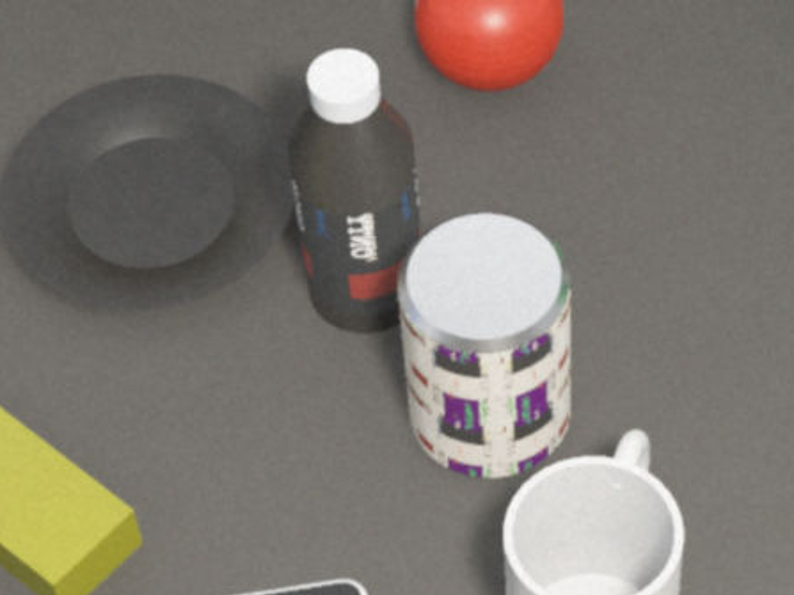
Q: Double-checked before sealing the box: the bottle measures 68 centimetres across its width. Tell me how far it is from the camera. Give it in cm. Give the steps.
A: 68 centimetres can't be right, so I'll go by the picture.
Physical size ≈ 5.4 cm
Opposite edges: (296, 199), (416, 184)
Size in pixels = sqrt((416 - 296)^2 + (199 - 184)^2) = 121 px
Focal length ≈ 2570 px
Distance = focal length * physical size / size in pixels = 2570 * 5.4 / 121 = 114.7 cm
